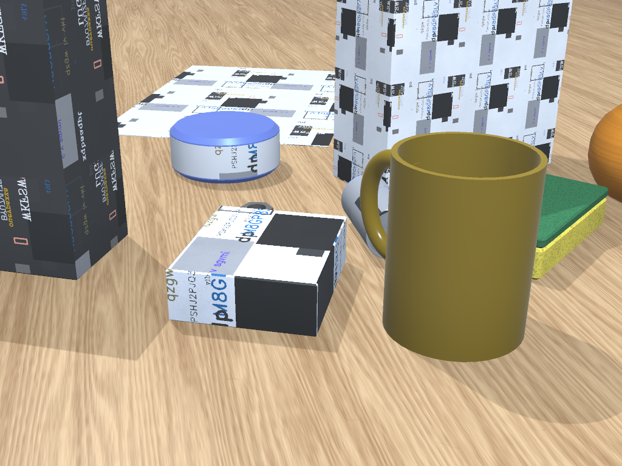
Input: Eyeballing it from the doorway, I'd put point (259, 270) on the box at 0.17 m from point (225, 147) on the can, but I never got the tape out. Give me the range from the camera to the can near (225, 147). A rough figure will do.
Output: 0.58 m
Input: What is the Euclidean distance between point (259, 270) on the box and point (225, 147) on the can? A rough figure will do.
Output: 0.2 m
